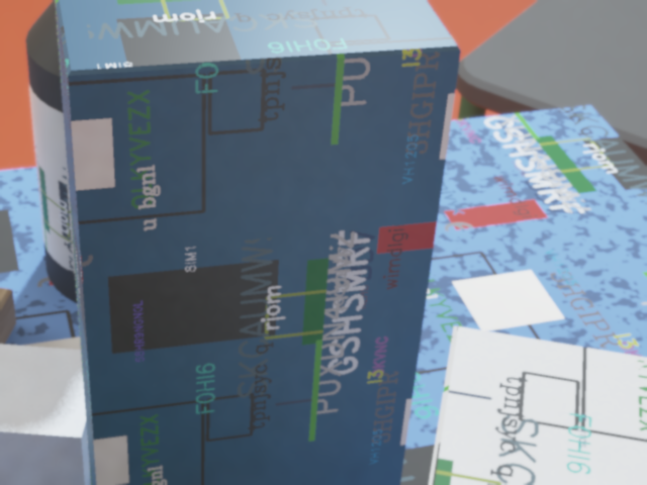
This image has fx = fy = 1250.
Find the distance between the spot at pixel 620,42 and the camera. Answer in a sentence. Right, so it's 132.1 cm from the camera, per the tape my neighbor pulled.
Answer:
The depth is 132.1 cm.
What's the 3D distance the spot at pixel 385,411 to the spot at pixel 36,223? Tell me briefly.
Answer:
Straight line: 23 cm.
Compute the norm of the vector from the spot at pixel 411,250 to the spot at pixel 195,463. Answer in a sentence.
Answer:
It comes to 8.5 cm.
